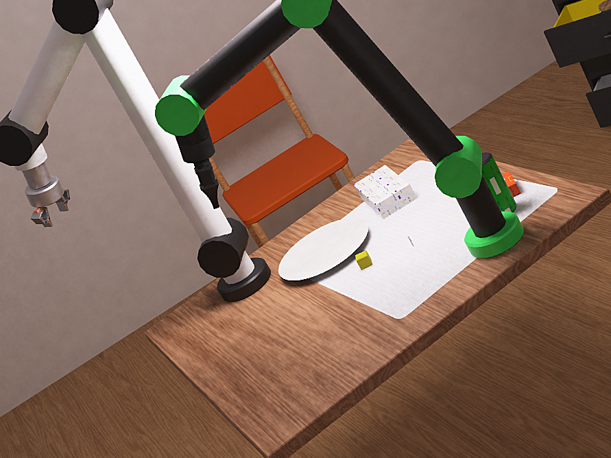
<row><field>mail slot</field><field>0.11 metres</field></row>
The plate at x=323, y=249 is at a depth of 2.61 metres.
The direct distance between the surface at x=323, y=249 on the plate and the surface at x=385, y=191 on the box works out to 0.2 metres.
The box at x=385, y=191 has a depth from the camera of 2.61 metres.
